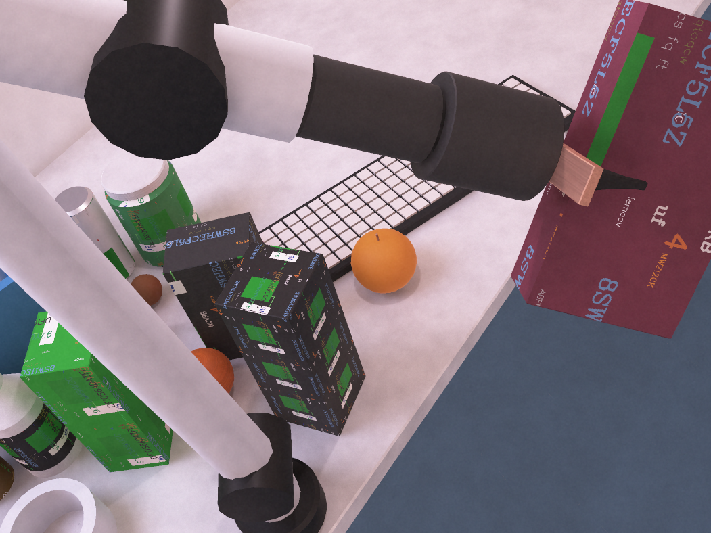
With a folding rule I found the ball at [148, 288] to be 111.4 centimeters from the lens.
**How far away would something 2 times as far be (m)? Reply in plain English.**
That would be 2.228 m.

